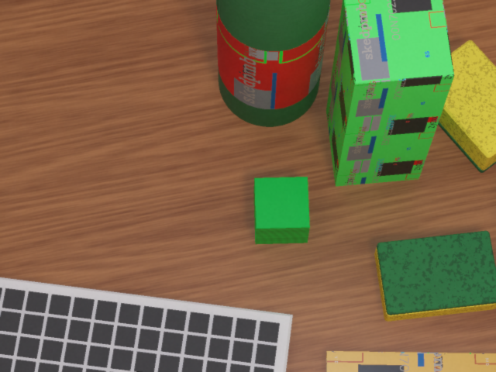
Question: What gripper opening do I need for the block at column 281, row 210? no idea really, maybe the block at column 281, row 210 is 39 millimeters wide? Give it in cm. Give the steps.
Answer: Depth ≈ 120.6 cm
Opposite edges: (254, 211), (309, 209)
Apparent span = √((309 − 254)² + (211 − 209)²) = 55 px
Focal length ≈ 1490 px
Physical span = depth × apparent span ÷ focal length = 120.6 × 55 ÷ 1490 = 4.5 cm
